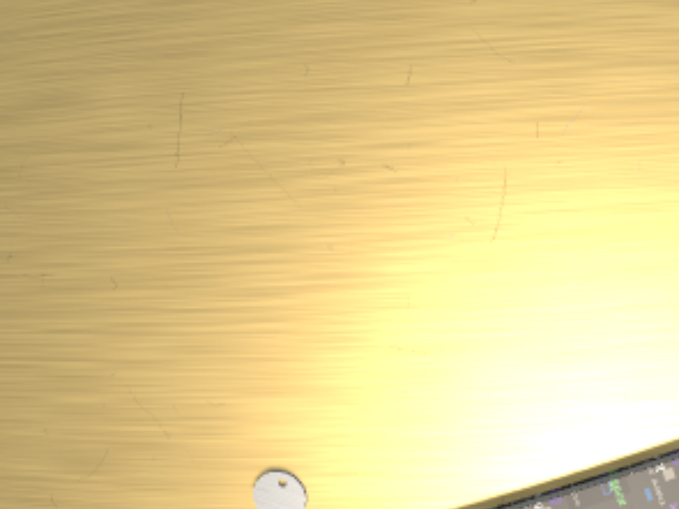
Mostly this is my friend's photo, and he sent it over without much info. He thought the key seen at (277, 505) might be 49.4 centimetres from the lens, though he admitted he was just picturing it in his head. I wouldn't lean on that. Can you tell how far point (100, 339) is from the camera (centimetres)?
46.7 centimetres
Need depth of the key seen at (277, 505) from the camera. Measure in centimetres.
45.5 centimetres
